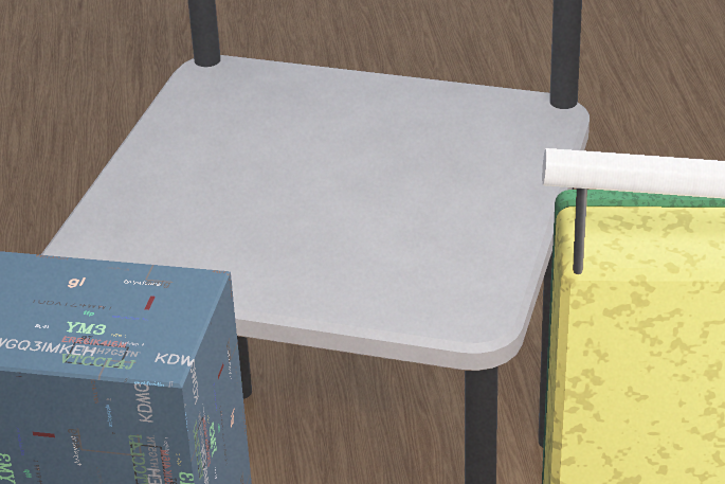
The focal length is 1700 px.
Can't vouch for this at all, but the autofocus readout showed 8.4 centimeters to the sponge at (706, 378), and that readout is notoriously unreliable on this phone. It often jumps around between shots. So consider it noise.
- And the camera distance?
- 37.9 centimeters
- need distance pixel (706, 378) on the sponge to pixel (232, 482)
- 18.7 centimeters
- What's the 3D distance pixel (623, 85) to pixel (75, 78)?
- 85.9 centimeters
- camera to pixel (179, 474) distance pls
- 47.3 centimeters
